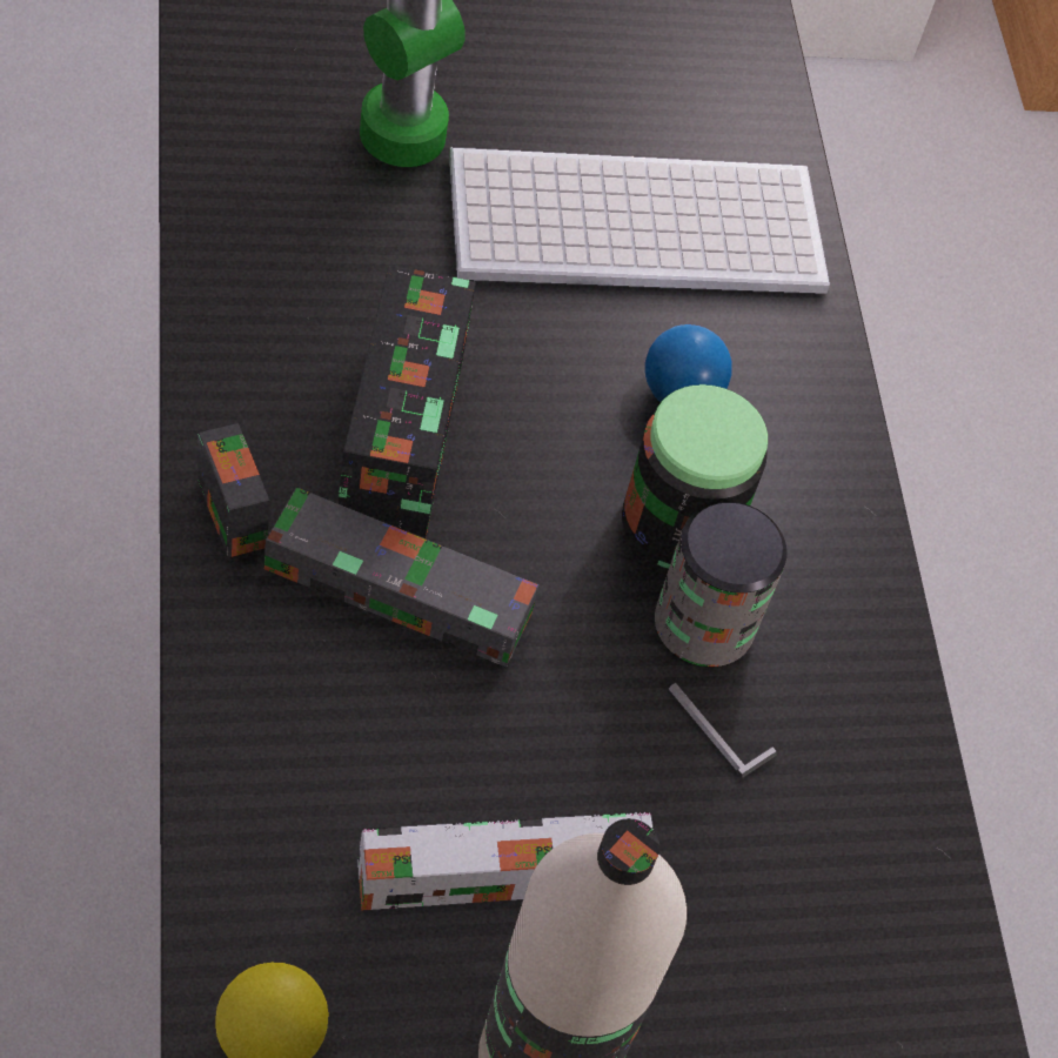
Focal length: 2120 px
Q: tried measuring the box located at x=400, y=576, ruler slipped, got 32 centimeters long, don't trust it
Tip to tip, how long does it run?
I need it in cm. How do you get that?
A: Depth: about 146.0 cm
Edges: (274, 525), (524, 626)
Apparent size = sqrt((524 - 274)^2 + (626 - 525)^2) = 270 px
Physical size = depth * apparent size / focal length = 146.0 * 270 / 2120 = 18.6 cm
